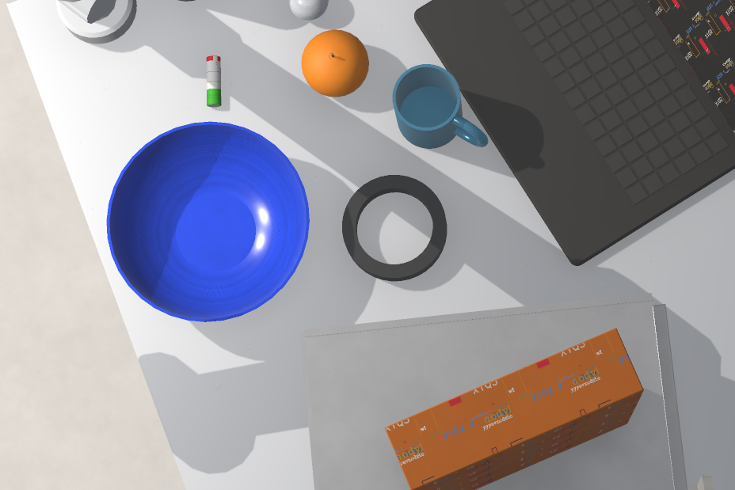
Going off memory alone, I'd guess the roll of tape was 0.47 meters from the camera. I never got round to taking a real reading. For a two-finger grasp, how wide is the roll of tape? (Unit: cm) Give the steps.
Depth ≈ 249.2 cm
Opposite edges: (342, 227), (446, 227)
Size in pixels = 446 − 342 = 104 px
Focal length ≈ 2530 px
True size = depth × size in pixels ÷ focal length = 249.2 × 104 ÷ 2530 = 10.2 cm
